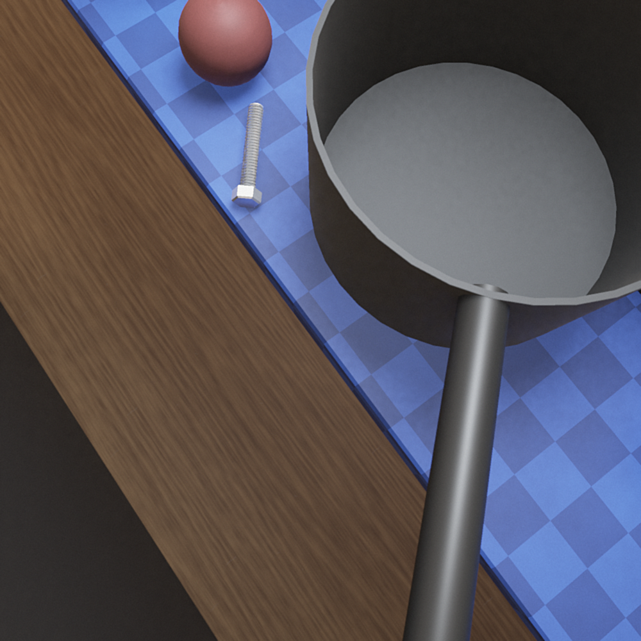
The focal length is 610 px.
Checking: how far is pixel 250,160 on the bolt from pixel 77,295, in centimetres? Close to 87.3 cm.
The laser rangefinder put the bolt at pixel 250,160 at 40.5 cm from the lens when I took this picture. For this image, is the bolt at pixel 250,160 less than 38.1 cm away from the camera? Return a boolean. False
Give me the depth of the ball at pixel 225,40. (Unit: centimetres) Depth: 37.9 cm.
